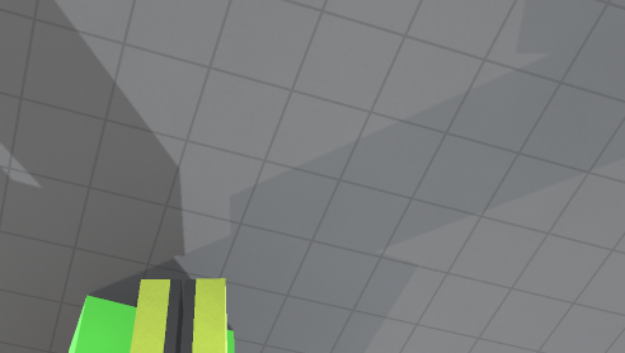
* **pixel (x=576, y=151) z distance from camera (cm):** 15
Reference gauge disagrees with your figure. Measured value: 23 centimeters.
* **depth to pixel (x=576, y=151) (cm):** 23
